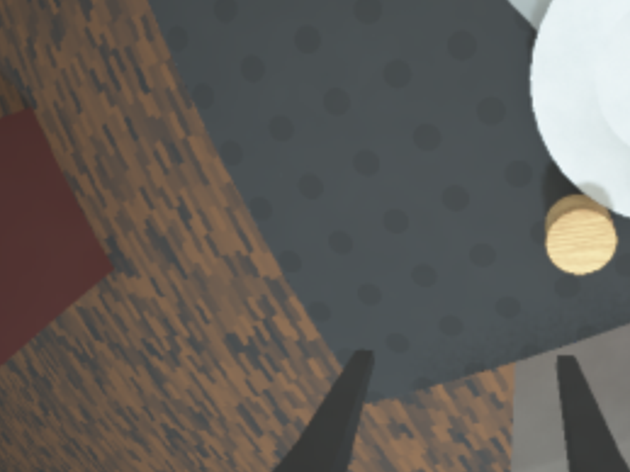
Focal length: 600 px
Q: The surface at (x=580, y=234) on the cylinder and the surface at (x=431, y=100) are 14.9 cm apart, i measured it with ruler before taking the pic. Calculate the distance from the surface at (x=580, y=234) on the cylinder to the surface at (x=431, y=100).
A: 14.9 cm
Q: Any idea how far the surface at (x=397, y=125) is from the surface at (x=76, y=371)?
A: 186.4 cm
